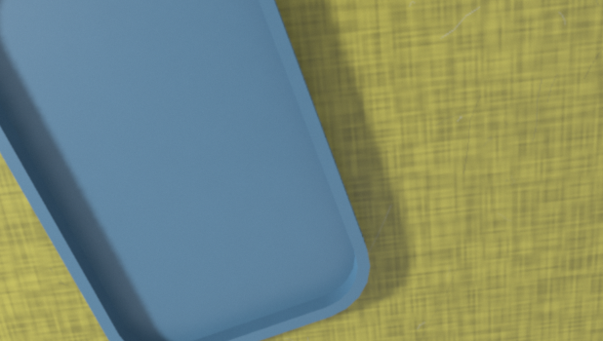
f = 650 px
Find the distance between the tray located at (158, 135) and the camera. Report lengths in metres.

Roughly 0.21 meters from the viewpoint.

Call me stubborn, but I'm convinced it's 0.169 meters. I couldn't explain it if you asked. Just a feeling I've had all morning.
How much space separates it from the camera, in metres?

It's 0.21 meters away.

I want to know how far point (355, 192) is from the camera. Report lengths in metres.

Approximately 0.223 meters.

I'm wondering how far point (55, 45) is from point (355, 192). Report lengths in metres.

Just about 0.107 meters.

